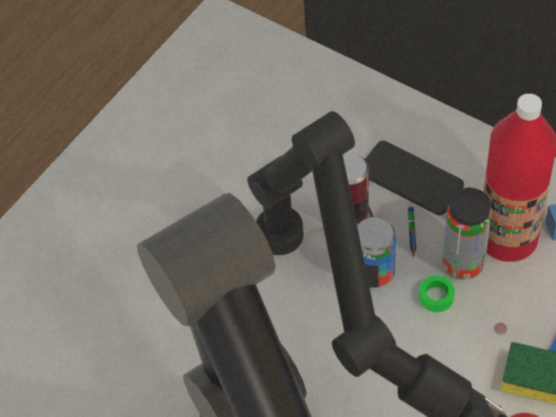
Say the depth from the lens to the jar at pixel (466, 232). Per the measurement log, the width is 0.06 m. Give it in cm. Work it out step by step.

True size = 6.0 cm (your figure)
Edges: (445, 231), (487, 235)
Apparent size = sqrt((487 - 445)^2 + (235 - 231)^2) = 42 px
Focal length: about 1340 px
Depth = focal length * true size / apparent size = 1340 * 6.0 / 42 = 191.4 cm
